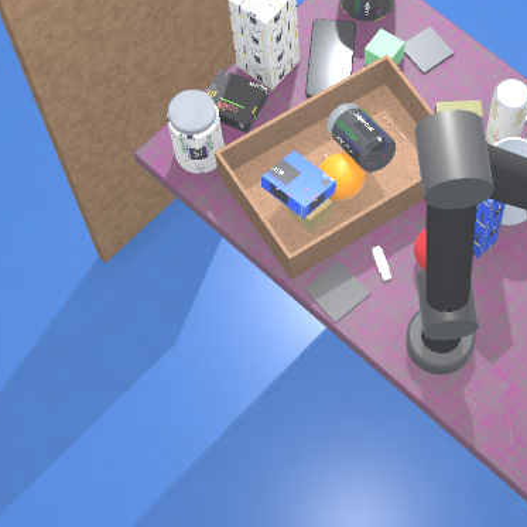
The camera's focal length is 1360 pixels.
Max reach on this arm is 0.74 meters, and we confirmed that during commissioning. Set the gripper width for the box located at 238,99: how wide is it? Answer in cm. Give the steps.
Distance from the camera ≈ 204.5 cm
Edges: (210, 88), (259, 112)
Size in pixels = √((259 − 210)² + (112 − 88)²) = 55 px
Physical size = distance from the camera × size in pixels ÷ focal length = 204.5 × 55 ÷ 1360 = 8.3 cm
